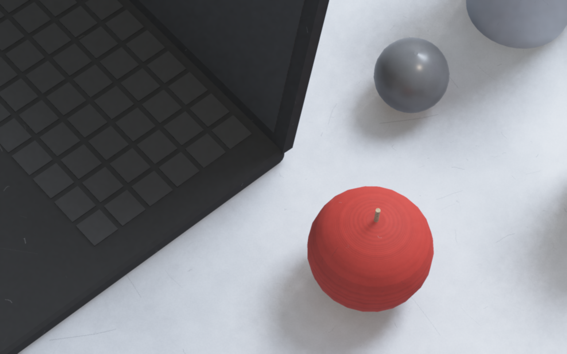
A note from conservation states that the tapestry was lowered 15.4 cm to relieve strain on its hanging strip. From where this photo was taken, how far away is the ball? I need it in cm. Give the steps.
True span ≈ 4.2 cm
Endpoints: (378, 91), (445, 58)
Span in pixels = √((445 − 378)² + (91 − 58)²) = 75 px
Focal length ≈ 1660 px
Depth = focal length × true span / span in pixels = 1660 × 4.2 / 75 = 93.0 cm
